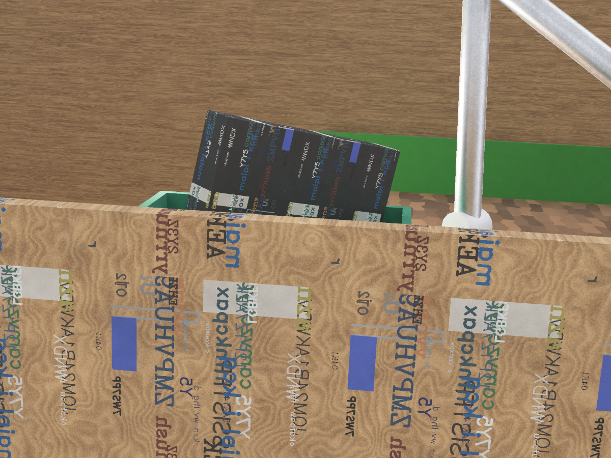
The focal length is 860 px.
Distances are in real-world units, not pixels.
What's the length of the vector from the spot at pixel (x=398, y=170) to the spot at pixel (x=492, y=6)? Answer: 175.2 cm
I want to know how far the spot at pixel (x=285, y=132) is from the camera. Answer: 115 cm
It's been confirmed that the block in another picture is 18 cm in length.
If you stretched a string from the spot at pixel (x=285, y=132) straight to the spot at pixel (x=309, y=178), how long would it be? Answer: 8 cm
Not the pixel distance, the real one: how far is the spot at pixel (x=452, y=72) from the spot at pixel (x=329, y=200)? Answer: 303.4 cm
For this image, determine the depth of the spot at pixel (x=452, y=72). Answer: 410 cm
